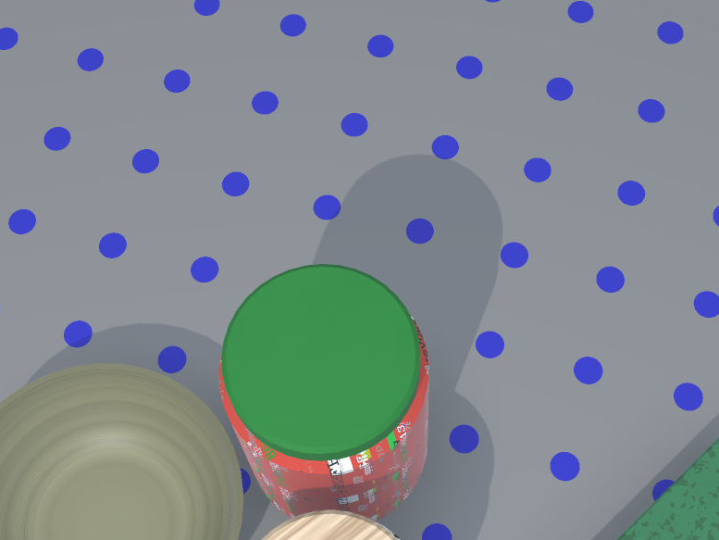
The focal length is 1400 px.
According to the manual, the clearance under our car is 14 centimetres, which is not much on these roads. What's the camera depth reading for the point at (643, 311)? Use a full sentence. Seen from the camera, the point at (643, 311) lies at a depth of 69.2 centimetres.
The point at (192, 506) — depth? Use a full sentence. The camera is separated from the point at (192, 506) by 65.8 centimetres.
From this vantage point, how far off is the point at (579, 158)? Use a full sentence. Relative to the camera, the point at (579, 158) sits at a depth of 72.5 centimetres.
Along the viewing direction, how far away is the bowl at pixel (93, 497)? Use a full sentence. The bowl at pixel (93, 497) is at a depth of 66.4 centimetres.
